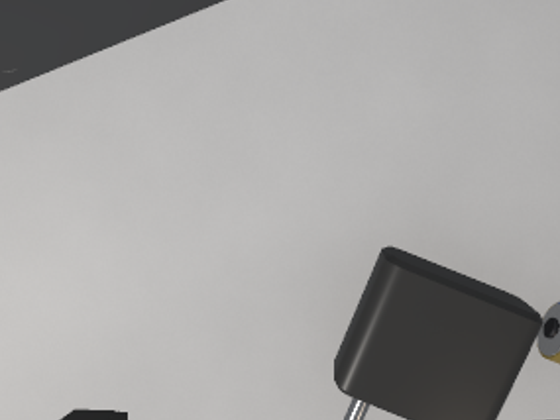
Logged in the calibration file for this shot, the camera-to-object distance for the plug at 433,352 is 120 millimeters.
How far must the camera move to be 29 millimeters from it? 91 millimeters
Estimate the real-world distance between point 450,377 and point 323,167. 67 millimeters
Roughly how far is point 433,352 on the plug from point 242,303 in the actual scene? 58 millimeters
